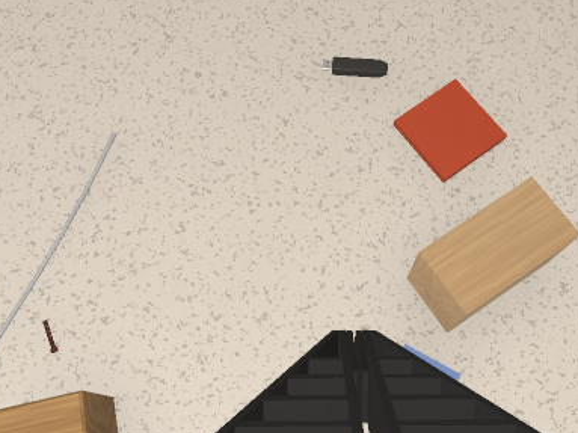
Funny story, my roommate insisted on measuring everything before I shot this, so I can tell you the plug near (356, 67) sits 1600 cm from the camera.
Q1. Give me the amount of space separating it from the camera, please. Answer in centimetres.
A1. 1600 cm can't be right. It looks like about 45.6 cm.

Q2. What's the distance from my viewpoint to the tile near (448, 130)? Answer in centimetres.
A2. 43.6 cm

